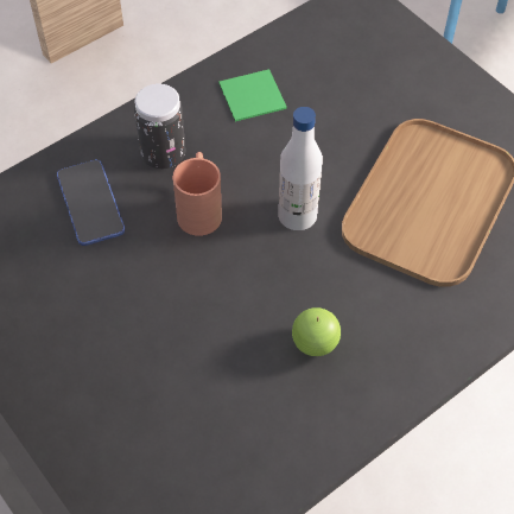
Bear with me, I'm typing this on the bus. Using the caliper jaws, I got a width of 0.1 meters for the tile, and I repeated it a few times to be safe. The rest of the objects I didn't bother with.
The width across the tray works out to 0.2 meters.
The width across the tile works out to 0.1 meters.
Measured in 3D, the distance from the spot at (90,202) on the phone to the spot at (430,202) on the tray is 0.6 meters.
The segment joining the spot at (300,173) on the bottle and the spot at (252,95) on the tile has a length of 0.3 meters.
